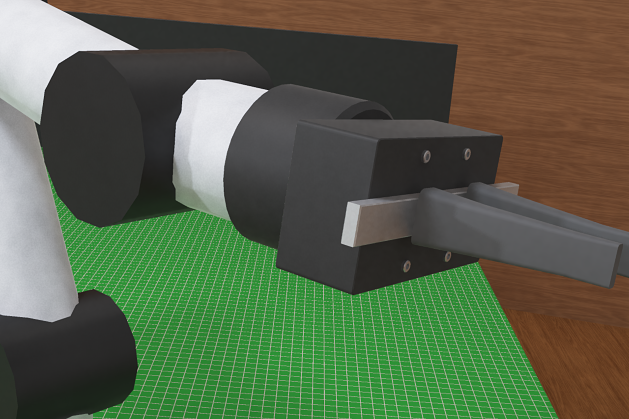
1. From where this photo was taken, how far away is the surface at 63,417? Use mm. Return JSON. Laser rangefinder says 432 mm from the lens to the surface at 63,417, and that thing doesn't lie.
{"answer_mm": 432}
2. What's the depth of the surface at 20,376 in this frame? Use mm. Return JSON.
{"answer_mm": 406}
